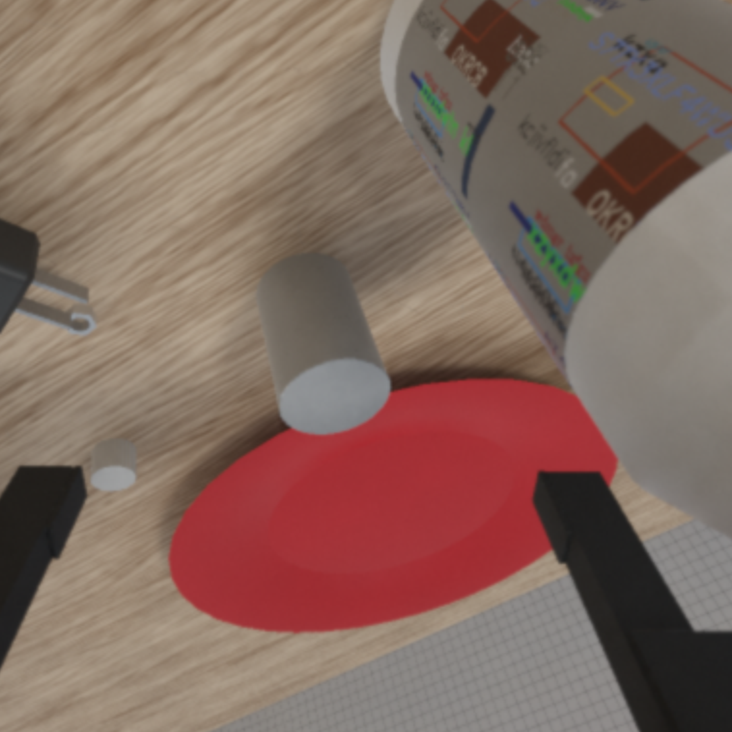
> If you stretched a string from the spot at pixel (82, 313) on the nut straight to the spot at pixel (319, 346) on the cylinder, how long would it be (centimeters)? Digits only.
8.5
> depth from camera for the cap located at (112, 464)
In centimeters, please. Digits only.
26.1
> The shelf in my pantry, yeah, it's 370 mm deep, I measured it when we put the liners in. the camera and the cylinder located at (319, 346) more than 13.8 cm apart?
Yes.
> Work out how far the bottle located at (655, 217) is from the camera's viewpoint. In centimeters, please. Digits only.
9.2
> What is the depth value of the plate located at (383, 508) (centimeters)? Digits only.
36.3
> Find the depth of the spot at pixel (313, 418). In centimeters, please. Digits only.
20.7
